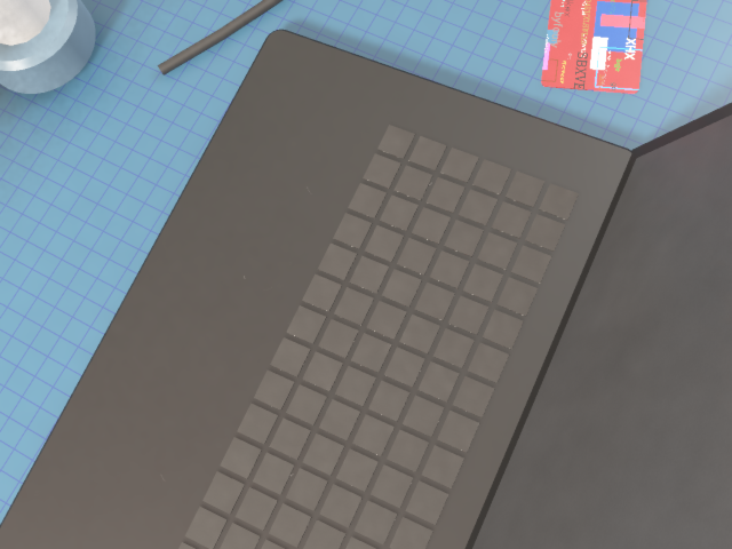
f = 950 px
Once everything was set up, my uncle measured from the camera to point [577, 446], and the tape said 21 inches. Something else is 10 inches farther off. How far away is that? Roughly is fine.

31 inches.

